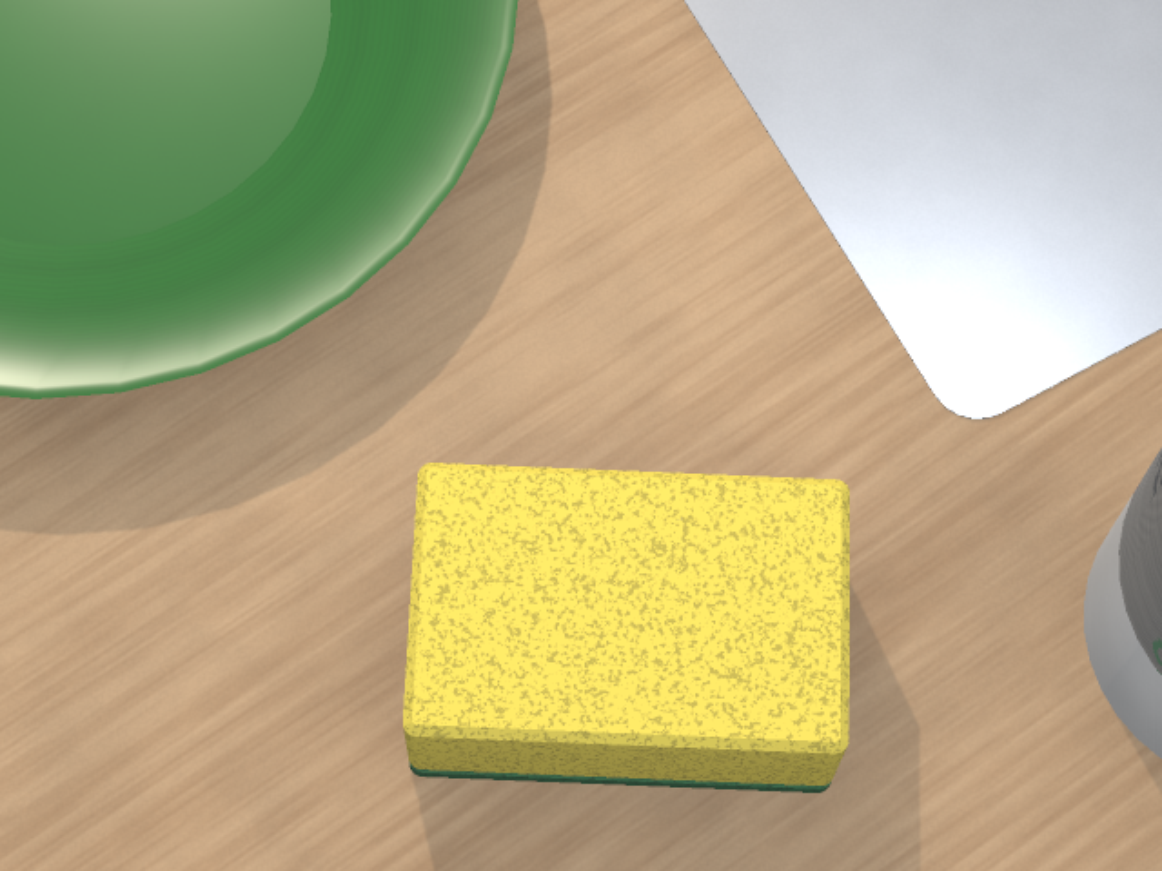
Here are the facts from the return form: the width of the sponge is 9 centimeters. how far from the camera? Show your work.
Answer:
Actual size ≈ 9.0 cm, as given
Edge pixels: (409, 619), (848, 637)
Size in pixels = √((848 - 409)² + (637 - 619)²) = 439 px
Focal length ≈ 2810 px
Depth = focal length · actual size / size in pixels = 2810 · 9.0 / 439 = 57.6 cm
